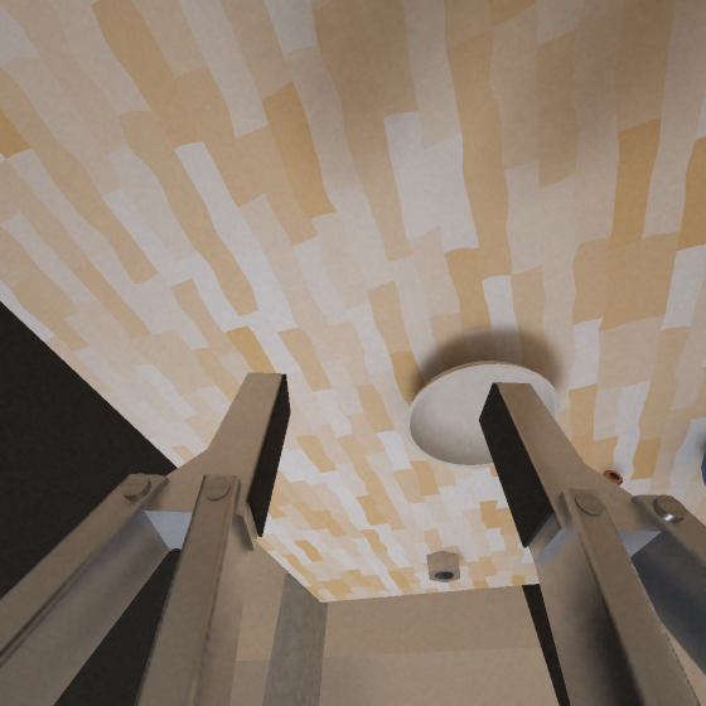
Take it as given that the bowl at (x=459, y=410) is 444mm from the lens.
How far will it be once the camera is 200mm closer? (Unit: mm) 244mm
